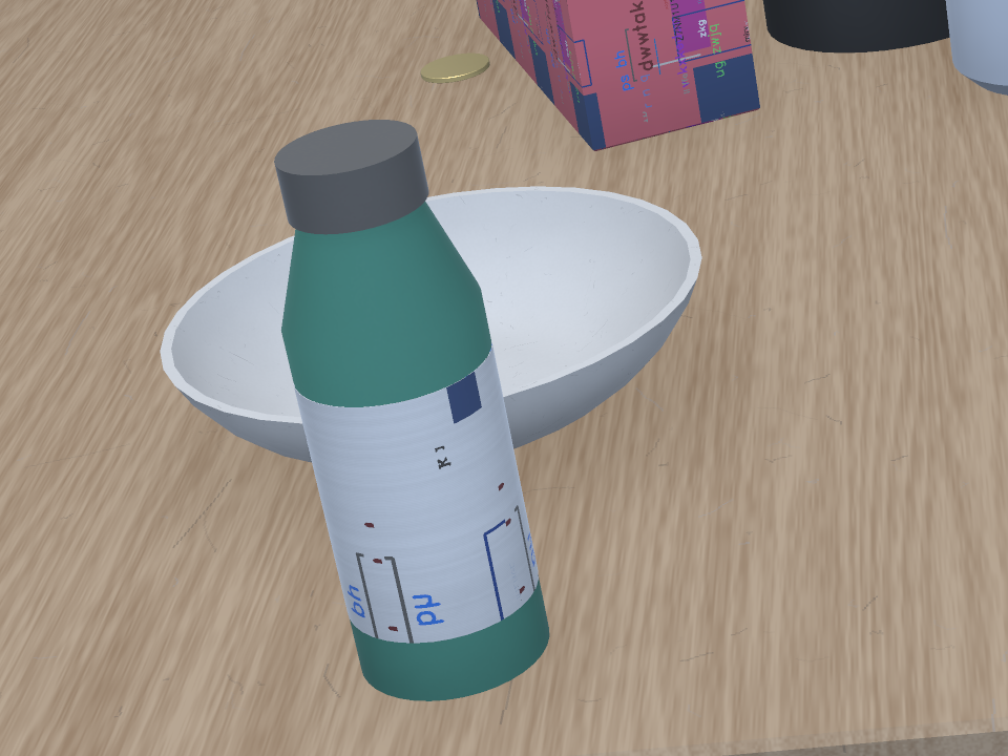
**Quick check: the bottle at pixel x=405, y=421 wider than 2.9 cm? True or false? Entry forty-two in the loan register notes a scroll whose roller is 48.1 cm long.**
true

